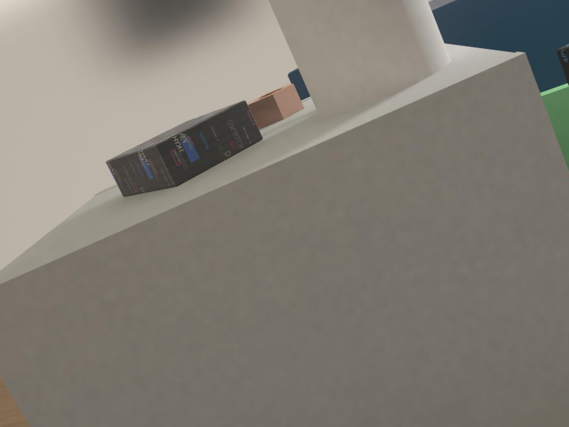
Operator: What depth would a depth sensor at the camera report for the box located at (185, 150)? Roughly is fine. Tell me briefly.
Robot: Maybe 18 in.
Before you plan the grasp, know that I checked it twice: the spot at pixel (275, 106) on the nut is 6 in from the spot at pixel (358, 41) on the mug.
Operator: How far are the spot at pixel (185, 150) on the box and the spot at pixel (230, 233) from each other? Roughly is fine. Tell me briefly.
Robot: It comes to 4 in.
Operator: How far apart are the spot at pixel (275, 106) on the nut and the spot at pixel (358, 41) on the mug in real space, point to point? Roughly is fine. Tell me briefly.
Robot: It comes to 6 in.
